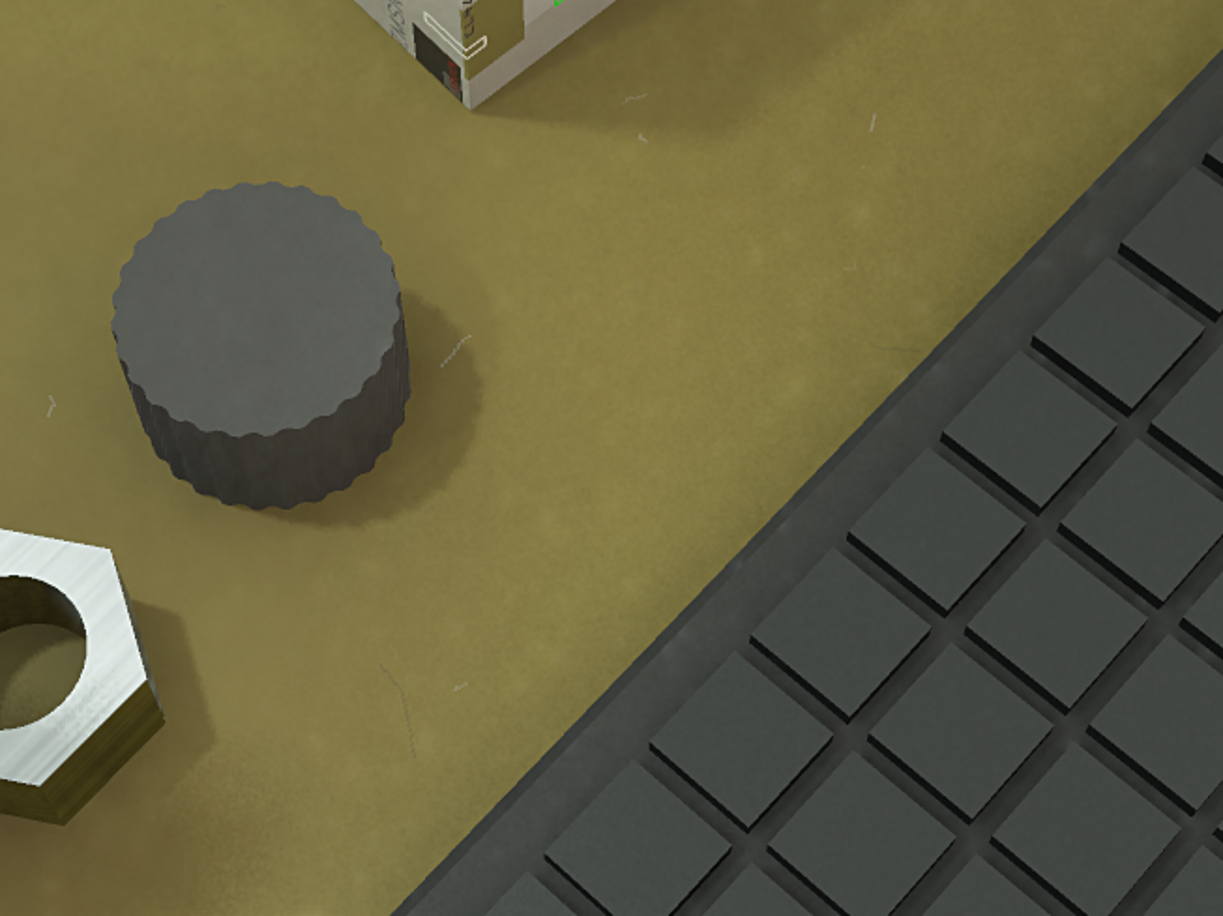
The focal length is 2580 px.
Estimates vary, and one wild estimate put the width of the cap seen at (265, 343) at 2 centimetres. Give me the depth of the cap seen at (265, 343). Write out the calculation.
Real size ≈ 3.7 cm
Opposite edges: (126, 378), (402, 313)
Size in pixels = sqrt((402 - 126)^2 + (378 - 313)^2) = 284 px
Depth = focal length * real size / size in pixels = 2580 * 3.7 / 284 = 33.6 cm
